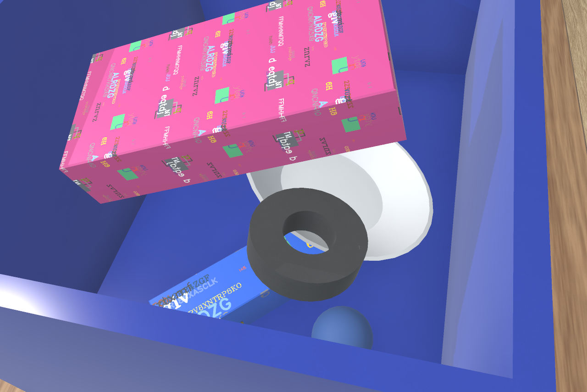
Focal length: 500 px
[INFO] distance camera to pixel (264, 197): 33.3cm
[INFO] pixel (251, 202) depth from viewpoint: 45.7cm
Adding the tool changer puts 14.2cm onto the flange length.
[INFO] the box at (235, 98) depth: 24.6cm
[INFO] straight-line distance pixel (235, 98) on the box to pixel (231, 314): 17.6cm
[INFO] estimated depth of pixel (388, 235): 36.1cm
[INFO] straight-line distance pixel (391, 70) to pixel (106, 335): 15.7cm
